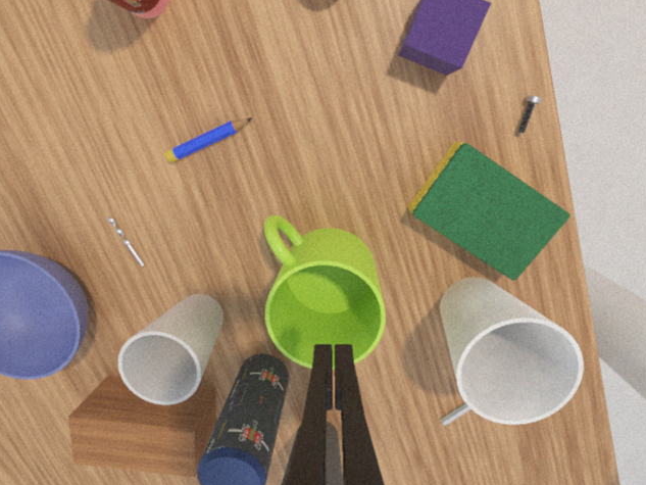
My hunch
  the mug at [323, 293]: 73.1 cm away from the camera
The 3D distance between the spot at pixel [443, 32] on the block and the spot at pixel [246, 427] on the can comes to 33.1 cm.
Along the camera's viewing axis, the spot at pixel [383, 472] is 45 cm out.
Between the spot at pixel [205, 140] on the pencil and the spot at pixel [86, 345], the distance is 26.2 cm.
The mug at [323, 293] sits 38.8 cm from the camera.
